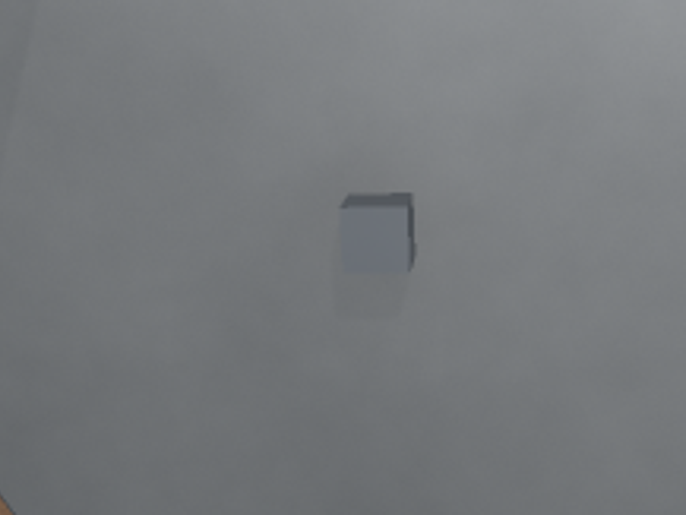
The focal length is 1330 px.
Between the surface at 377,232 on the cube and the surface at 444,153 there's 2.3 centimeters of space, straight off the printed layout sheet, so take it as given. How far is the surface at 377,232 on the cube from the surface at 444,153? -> 2.3 centimeters
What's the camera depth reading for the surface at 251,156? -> about 27.9 centimeters
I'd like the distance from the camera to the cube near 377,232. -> about 26.5 centimeters
